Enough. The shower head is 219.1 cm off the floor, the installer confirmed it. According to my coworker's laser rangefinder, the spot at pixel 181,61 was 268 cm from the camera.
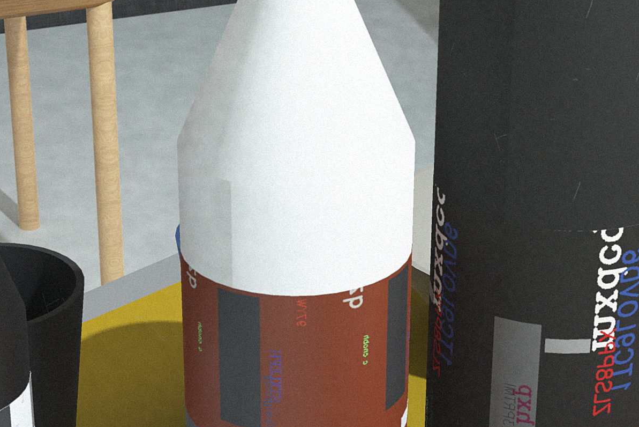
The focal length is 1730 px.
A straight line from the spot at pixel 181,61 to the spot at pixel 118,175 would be 94.2 cm long.
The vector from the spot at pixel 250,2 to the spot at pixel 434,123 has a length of 199 cm.
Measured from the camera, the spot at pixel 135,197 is 220.8 cm away.
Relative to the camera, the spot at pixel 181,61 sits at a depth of 268 cm.
